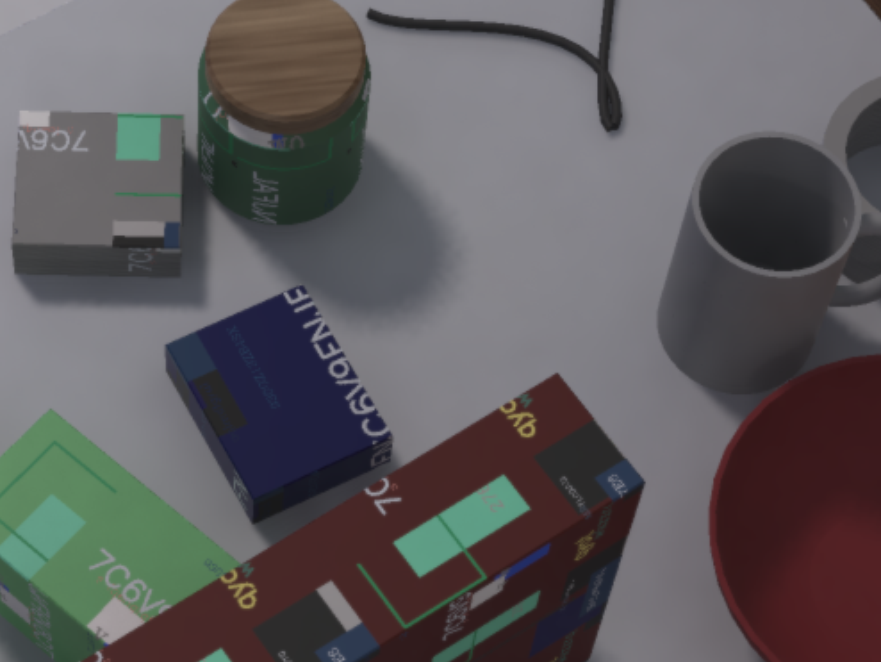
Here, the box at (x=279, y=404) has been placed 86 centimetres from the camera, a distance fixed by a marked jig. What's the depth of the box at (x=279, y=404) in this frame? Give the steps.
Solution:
Depth = 86.0 cm (as stated)
There's nothing to calculate: the depth is 86.0 cm.
